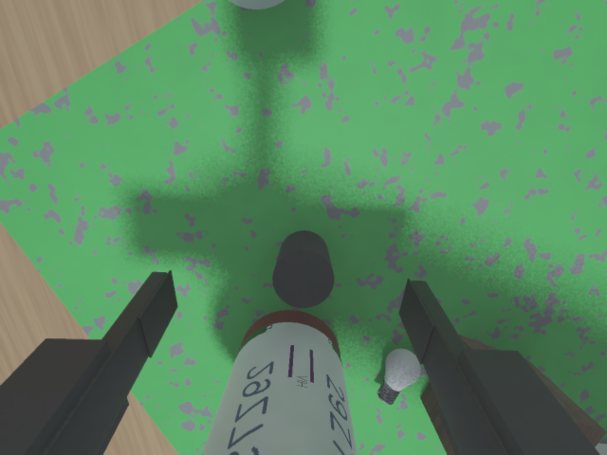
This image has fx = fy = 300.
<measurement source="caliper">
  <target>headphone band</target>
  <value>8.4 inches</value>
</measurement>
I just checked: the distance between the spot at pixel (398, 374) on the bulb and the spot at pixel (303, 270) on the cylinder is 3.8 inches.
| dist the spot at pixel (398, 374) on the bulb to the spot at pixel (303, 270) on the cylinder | 3.8 inches. |
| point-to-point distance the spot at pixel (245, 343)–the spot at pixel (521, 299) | 6.9 inches. |
